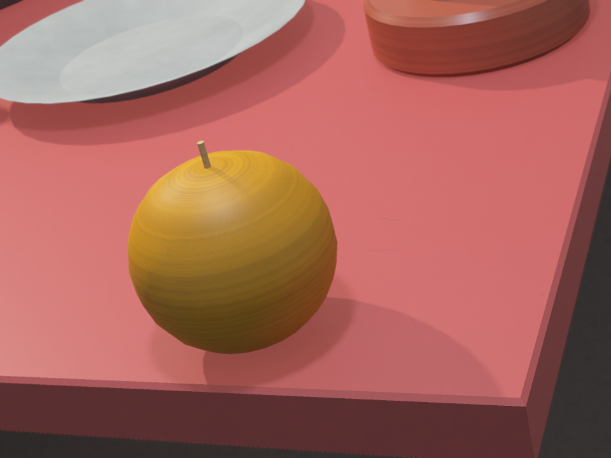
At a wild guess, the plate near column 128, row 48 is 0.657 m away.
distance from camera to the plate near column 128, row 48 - 0.781 m
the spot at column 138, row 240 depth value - 0.42 m
